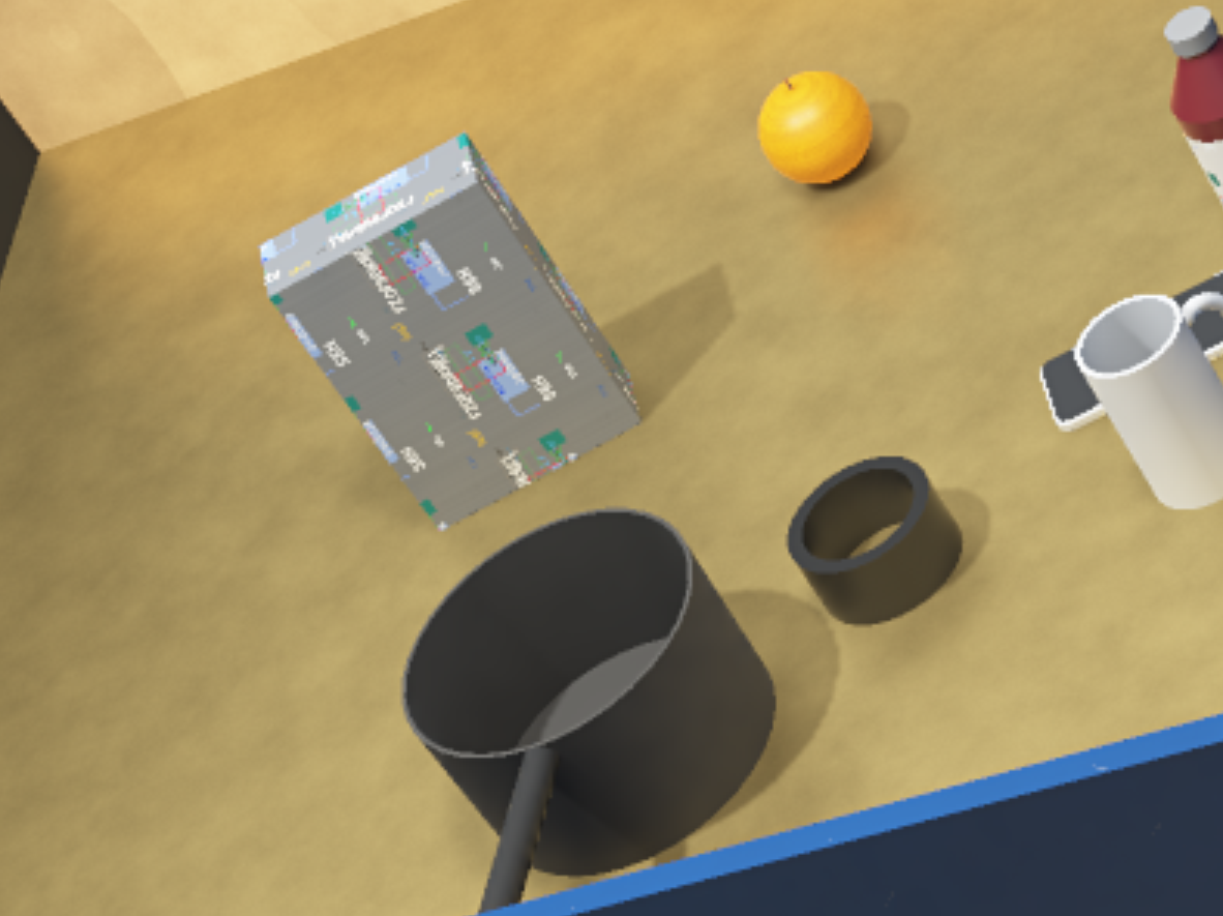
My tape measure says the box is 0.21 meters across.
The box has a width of 0.21 meters.
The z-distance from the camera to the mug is 3.75 meters.
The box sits 4.16 meters from the camera.
